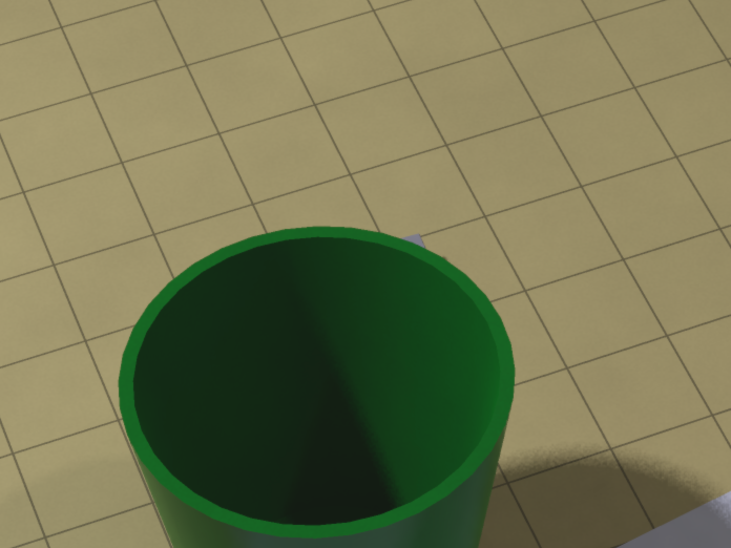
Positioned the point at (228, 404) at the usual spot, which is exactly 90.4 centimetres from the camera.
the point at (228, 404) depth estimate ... 90.4 centimetres
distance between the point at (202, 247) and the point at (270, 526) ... 22.1 centimetres
